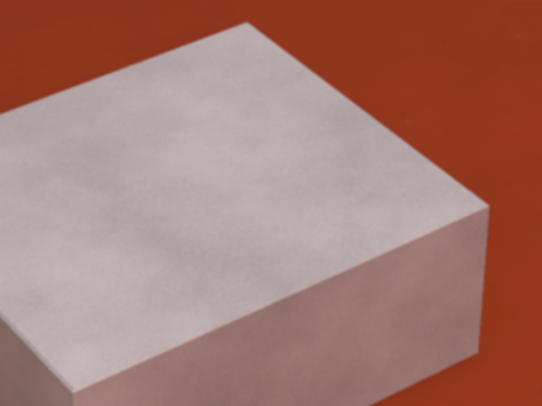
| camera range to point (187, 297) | 22.1 inches |
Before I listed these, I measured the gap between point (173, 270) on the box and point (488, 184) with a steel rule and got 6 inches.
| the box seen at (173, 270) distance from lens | 21.7 inches |
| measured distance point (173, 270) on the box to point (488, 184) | 6 inches |
